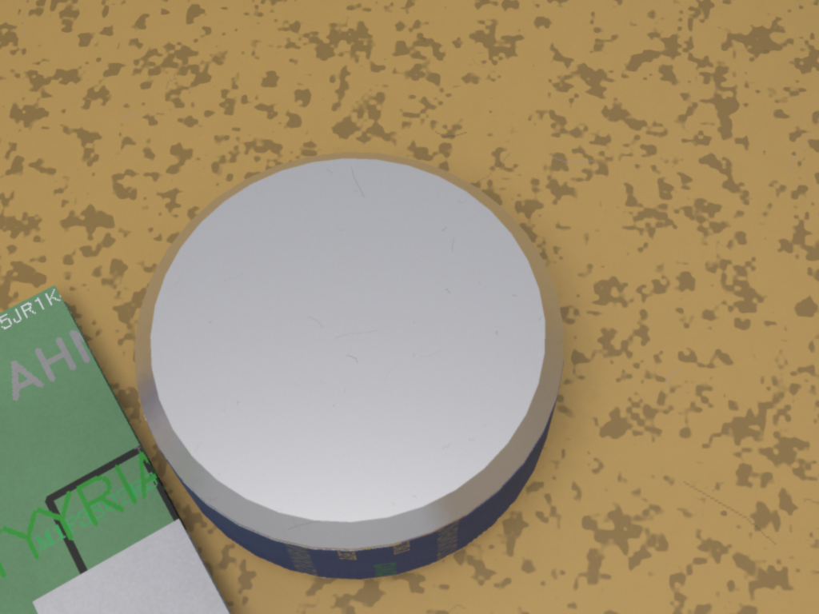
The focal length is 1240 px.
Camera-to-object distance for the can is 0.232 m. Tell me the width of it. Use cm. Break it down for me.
Depth ~ 23.2 cm (given)
Edges: (178, 477), (533, 246)
Span in pixels = sqrt((533 - 178)**2 + (477 - 246)**2) = 424 px
Actual span = depth * span in pixels / focal length = 23.2 * 424 / 1240 = 7.9 cm
